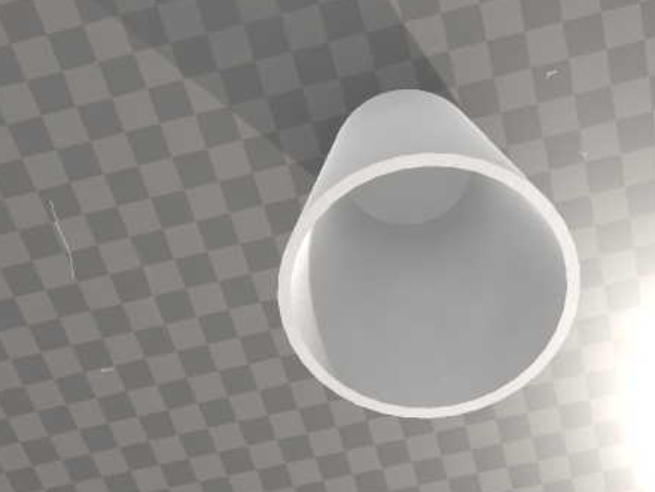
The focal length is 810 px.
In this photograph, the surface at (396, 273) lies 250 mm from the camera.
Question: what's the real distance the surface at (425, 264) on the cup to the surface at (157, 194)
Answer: Roughly 94 mm

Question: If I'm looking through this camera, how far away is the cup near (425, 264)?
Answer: Roughly 254 mm

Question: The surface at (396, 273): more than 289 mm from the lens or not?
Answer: No

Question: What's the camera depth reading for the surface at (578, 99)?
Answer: Roughly 257 mm

